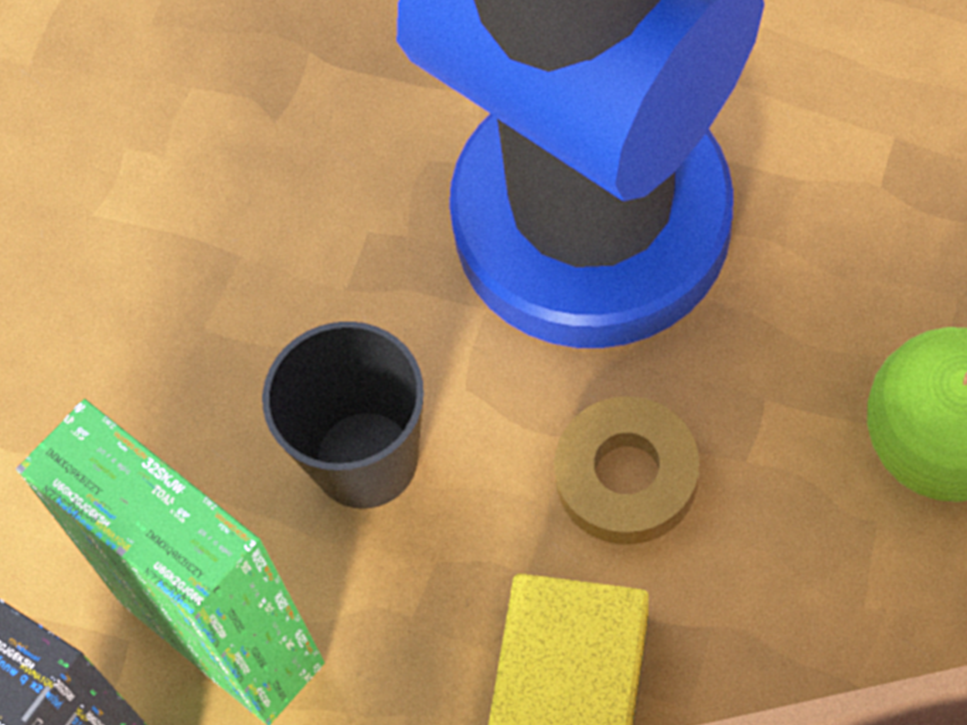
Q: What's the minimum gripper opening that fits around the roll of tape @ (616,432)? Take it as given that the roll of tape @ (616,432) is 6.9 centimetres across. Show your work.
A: Actual span = 6.9 cm (from the question)
So the width is 6.9 cm.
